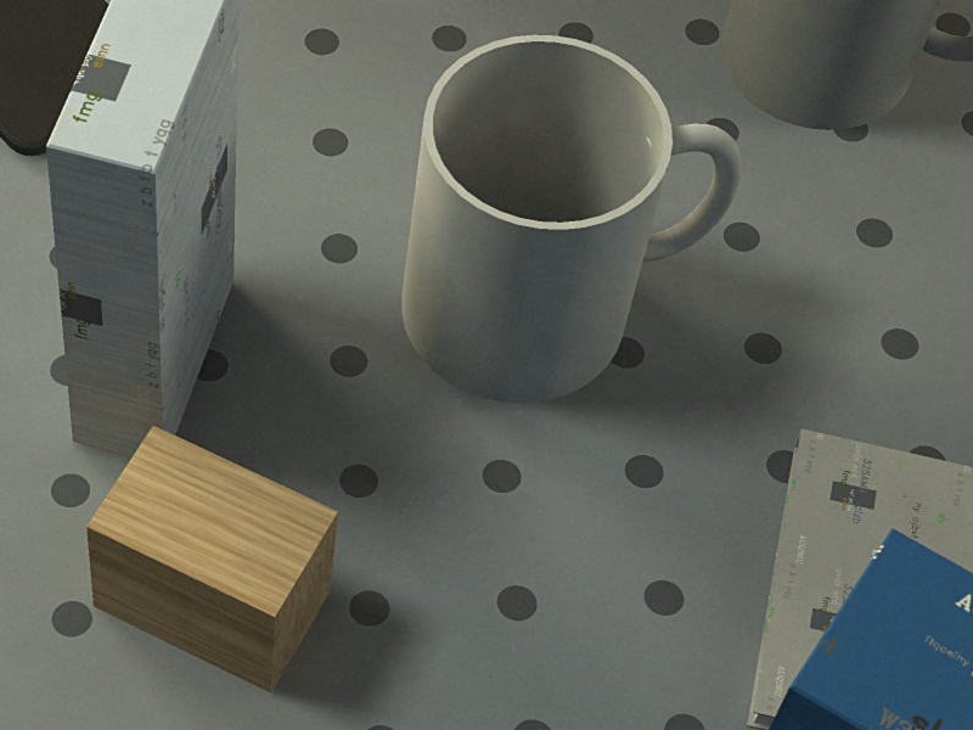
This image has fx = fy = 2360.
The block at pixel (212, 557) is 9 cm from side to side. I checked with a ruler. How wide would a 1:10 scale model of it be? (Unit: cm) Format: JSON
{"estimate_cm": 0.9}
